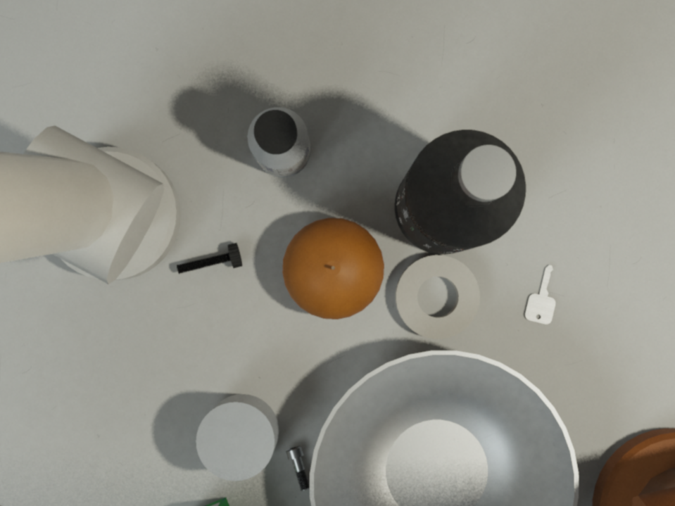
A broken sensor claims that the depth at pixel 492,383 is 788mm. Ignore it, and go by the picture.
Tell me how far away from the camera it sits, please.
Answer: Roughly 939mm.
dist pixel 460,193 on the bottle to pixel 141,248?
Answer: Roughly 320mm.
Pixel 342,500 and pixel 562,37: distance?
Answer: Roughly 401mm.
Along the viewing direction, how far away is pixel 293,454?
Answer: Roughly 962mm.
